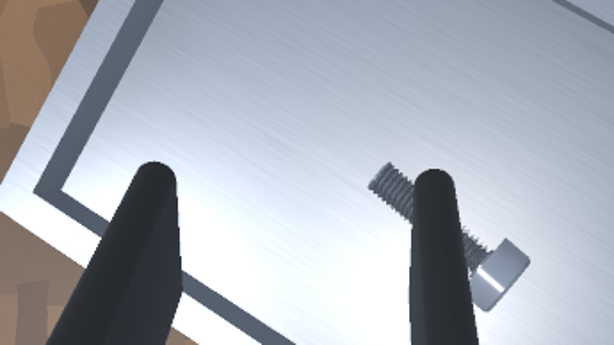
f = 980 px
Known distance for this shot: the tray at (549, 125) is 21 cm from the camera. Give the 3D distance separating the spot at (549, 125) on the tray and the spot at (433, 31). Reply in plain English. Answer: It comes to 3.3 cm.
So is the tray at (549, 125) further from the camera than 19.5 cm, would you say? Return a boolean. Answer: True
